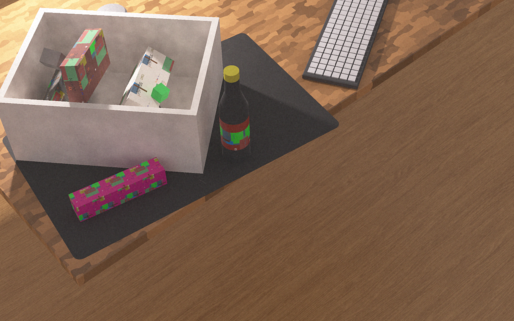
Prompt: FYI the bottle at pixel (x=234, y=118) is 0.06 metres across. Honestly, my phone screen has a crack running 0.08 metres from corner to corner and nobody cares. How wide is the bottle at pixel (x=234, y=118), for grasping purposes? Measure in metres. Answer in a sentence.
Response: The width of the bottle at pixel (x=234, y=118) is 0.06 metres.

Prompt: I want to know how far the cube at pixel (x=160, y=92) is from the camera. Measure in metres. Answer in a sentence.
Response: The distance between the lens and the cube at pixel (x=160, y=92) is 1.59 metres.

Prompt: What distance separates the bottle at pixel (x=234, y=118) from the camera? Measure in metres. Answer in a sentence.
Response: The bottle at pixel (x=234, y=118) sits 1.55 metres from the camera.

